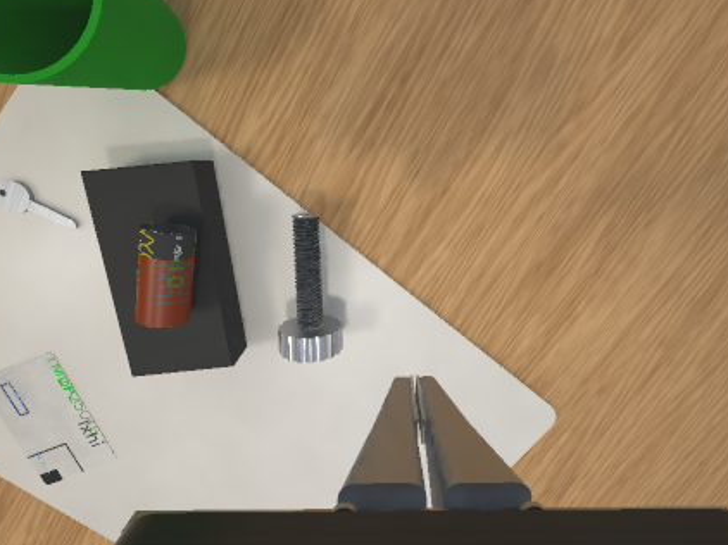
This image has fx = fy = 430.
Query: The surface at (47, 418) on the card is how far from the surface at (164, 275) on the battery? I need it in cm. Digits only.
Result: 16.9
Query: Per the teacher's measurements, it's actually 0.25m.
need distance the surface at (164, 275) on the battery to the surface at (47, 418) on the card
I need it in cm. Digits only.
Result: 25
